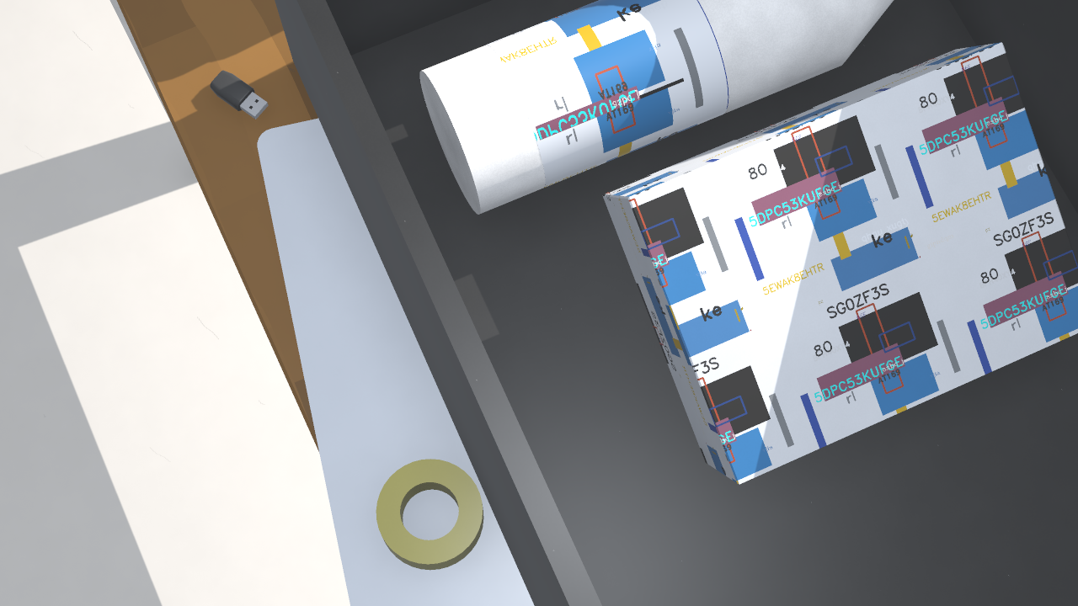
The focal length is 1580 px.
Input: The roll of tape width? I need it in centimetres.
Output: about 5.8 centimeters
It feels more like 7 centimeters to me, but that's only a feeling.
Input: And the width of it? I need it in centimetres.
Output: about 5.8 centimeters
